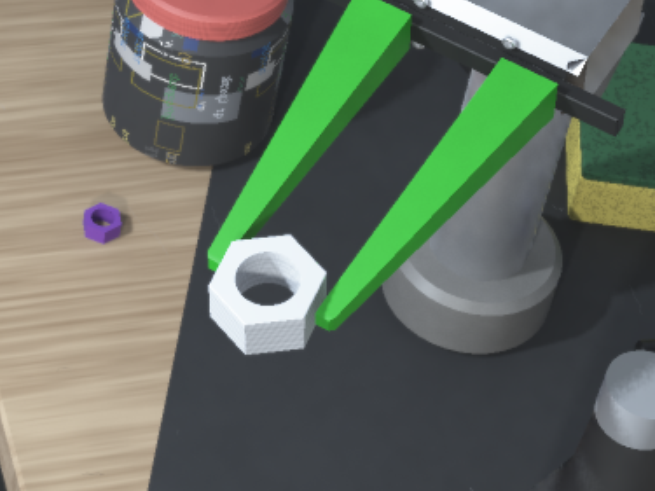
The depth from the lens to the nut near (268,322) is 815 millimetres.
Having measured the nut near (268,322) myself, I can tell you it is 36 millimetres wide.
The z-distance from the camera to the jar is 1205 millimetres.
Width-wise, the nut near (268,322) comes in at 36 millimetres.
